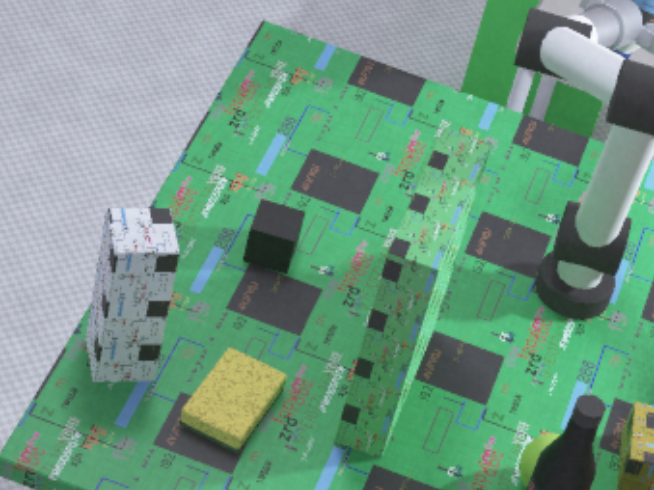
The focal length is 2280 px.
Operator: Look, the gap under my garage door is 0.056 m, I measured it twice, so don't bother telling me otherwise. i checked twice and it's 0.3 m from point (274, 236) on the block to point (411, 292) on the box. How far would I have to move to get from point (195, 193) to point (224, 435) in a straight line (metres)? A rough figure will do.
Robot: 0.3 m
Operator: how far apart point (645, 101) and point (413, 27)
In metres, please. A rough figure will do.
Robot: 1.8 m
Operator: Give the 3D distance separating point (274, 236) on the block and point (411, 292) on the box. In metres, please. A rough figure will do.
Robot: 0.3 m
